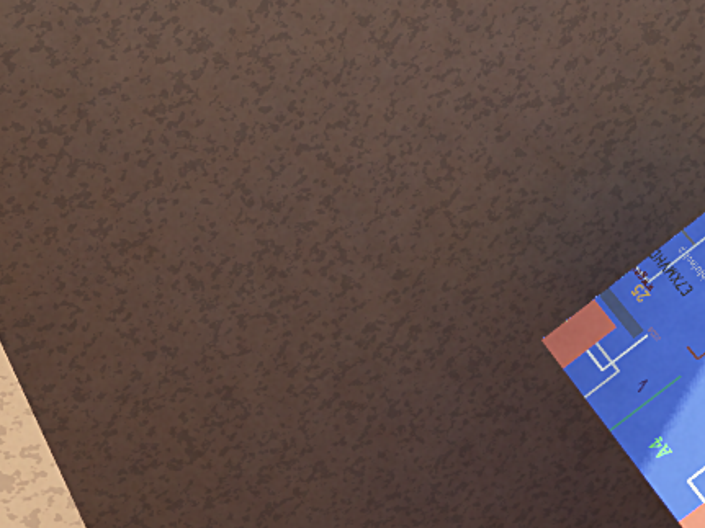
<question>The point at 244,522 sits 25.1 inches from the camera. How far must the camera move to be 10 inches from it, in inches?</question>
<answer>15.1 inches</answer>
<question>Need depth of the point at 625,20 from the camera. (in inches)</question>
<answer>23 inches</answer>
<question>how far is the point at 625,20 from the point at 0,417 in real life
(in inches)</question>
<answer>10.1 inches</answer>
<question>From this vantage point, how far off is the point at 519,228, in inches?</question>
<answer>24.1 inches</answer>
